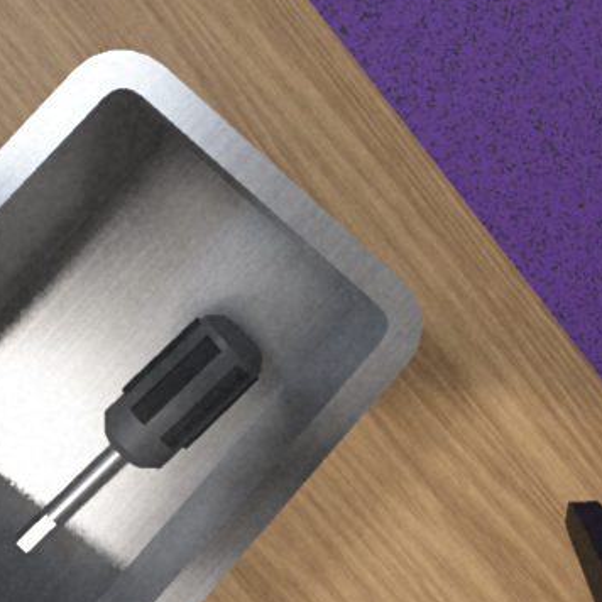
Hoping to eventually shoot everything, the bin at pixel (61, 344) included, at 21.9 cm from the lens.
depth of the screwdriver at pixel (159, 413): 17 cm
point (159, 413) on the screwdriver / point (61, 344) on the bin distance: 3.8 cm
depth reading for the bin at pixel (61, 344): 18.9 cm
